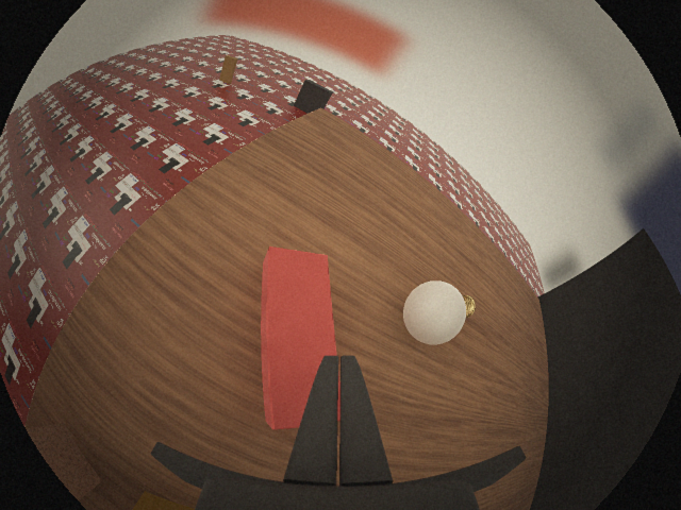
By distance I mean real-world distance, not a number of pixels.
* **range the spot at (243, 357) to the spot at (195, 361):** 3 cm
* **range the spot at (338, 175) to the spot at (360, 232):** 9 cm
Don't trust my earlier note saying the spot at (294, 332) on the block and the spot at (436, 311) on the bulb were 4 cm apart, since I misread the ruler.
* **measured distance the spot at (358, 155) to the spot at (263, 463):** 38 cm
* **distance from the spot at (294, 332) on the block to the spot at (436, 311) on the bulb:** 11 cm
